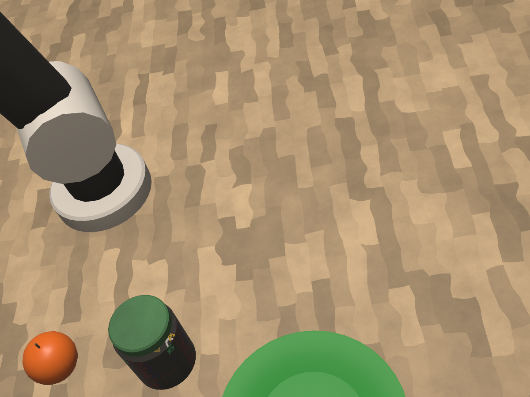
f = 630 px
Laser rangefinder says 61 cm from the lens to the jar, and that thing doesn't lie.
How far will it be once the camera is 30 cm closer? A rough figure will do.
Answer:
31 cm
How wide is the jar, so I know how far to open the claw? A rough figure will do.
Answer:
approx. 7 cm
